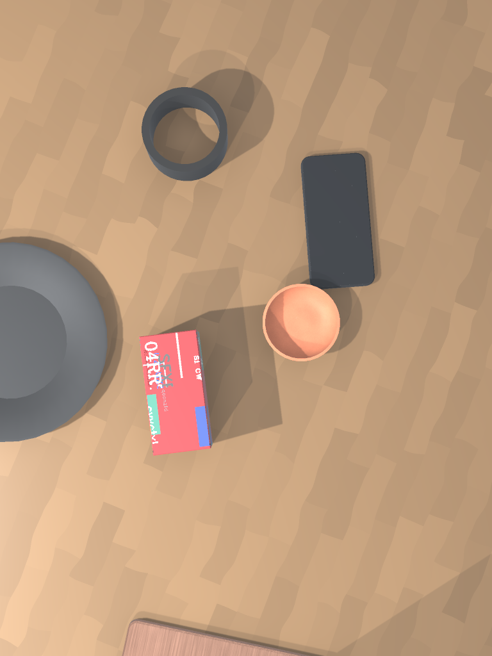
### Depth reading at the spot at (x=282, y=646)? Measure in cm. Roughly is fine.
102

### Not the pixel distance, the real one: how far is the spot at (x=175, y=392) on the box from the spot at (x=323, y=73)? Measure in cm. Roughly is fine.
40

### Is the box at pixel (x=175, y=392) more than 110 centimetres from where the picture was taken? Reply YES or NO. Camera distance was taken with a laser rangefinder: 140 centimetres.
YES

